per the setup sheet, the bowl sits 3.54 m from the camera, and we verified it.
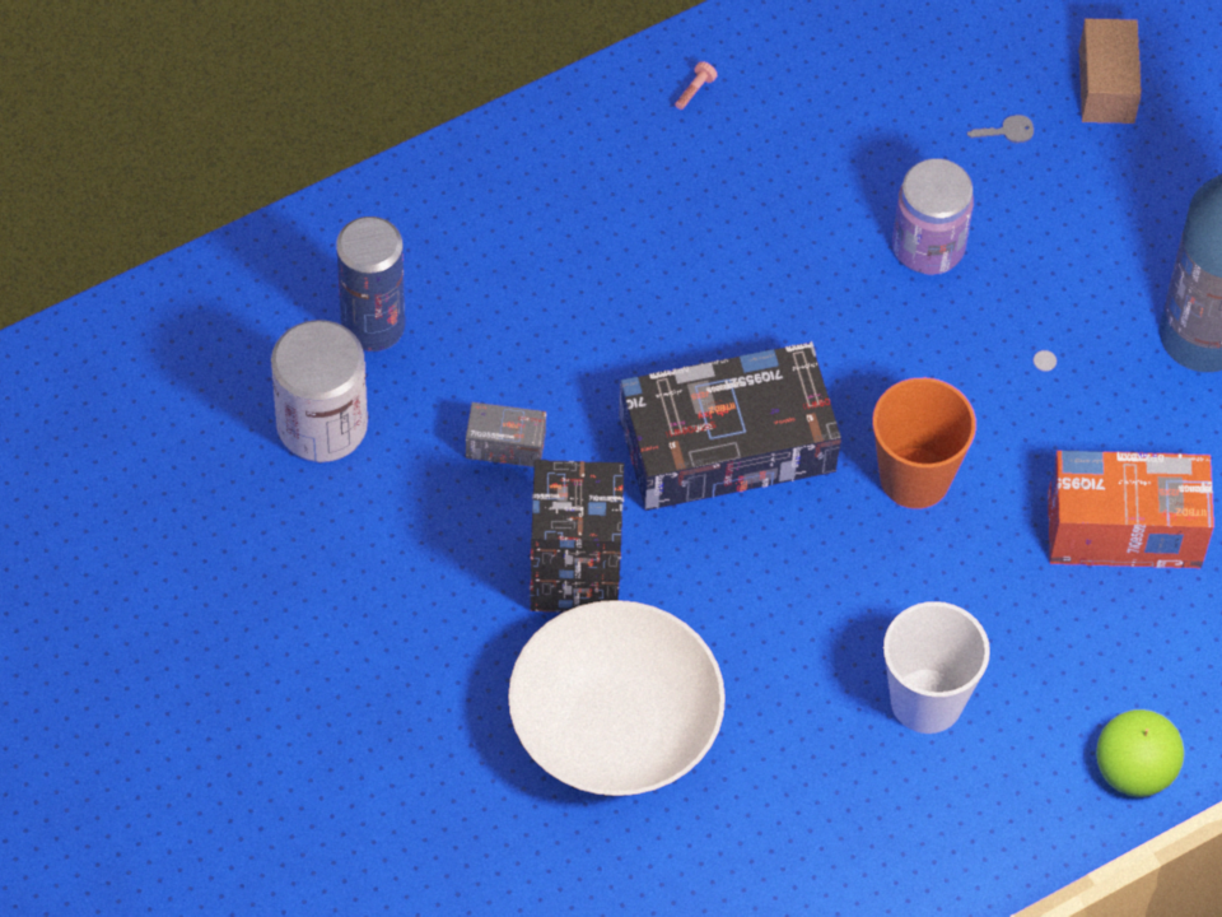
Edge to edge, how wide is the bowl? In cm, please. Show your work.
Depth = 354.0 cm, as given
Edge pixels: (509, 698), (723, 698)
Size in the image = 723 − 509 = 214 px
Focal length ≈ 4500 px
True size = depth × size in the image / focal length = 354.0 × 214 / 4500 = 16.8 cm
